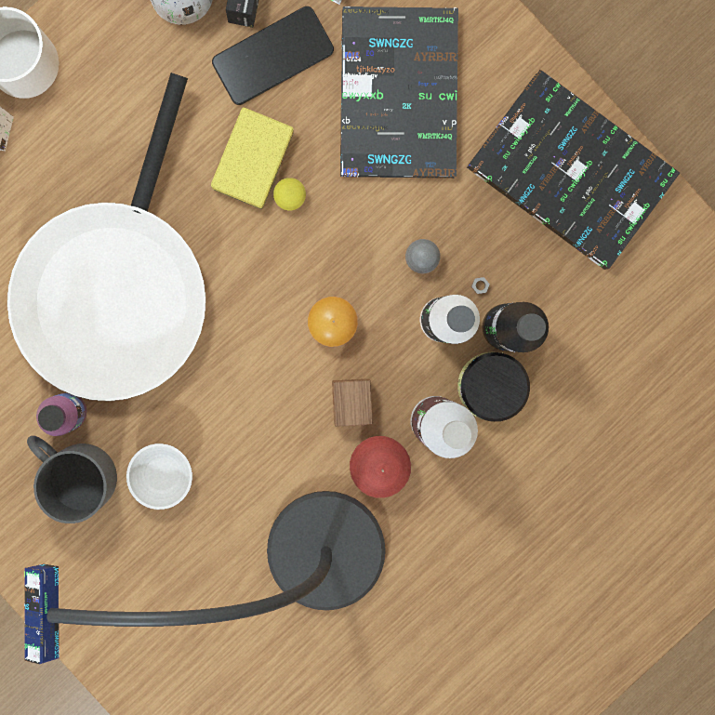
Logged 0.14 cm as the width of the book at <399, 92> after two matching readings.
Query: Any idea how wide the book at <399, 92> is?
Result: 0.14 cm can't be right. It looks like about 0.14 metres.
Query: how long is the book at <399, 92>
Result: 0.21 metres.
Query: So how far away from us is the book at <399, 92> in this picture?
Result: 1.5 metres.
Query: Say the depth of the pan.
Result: 1.51 metres.
